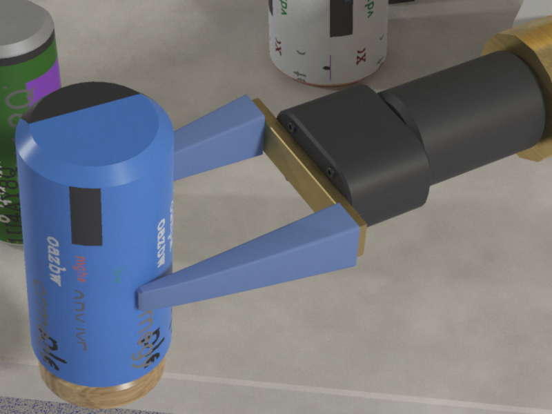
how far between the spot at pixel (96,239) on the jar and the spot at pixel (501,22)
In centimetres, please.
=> 49.4 cm
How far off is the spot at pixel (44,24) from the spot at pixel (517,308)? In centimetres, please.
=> 28.8 cm
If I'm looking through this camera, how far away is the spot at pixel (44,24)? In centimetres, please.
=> 86.2 cm
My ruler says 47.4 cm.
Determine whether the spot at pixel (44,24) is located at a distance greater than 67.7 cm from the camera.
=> No
